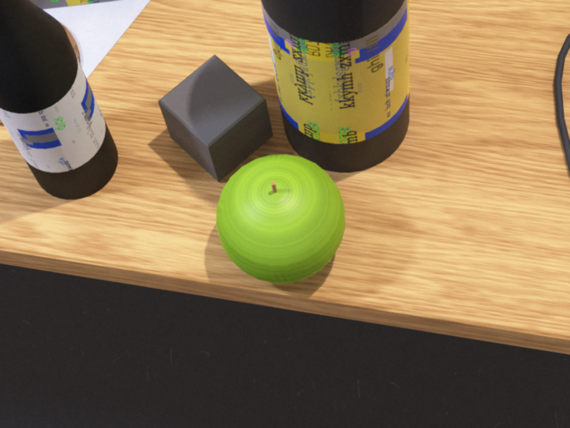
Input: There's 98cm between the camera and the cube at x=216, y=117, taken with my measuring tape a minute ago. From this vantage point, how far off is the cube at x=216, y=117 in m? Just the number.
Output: 0.98
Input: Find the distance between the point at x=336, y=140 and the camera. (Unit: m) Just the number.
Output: 0.97
